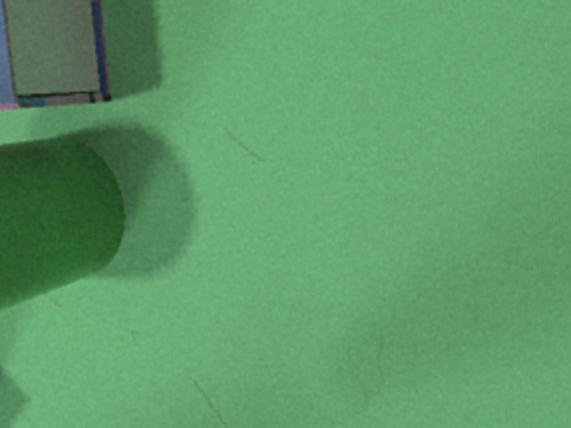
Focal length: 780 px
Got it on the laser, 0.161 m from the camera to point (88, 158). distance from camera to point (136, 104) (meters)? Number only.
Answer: 0.159
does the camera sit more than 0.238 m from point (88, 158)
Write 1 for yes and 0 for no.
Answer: 0
